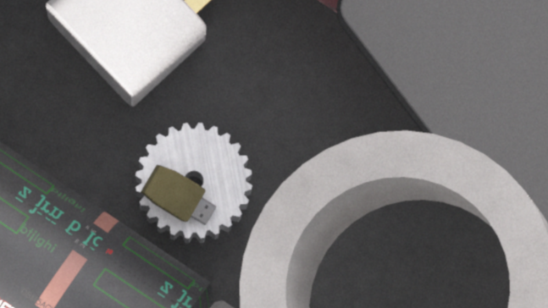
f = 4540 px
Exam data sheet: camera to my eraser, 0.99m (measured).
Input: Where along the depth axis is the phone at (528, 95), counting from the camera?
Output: roughly 1.58m
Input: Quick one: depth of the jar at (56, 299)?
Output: roughly 1.58m
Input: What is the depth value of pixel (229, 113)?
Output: roughly 1.66m
